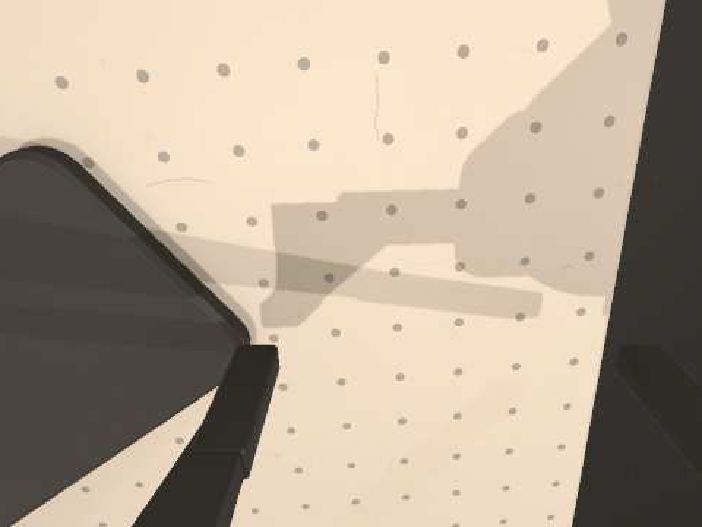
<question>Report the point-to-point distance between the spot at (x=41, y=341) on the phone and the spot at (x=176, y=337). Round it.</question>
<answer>3 cm.</answer>
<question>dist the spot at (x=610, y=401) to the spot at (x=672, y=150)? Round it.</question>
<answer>60 cm.</answer>
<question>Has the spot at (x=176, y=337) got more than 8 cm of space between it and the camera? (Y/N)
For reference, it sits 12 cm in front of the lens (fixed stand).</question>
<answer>Y.</answer>
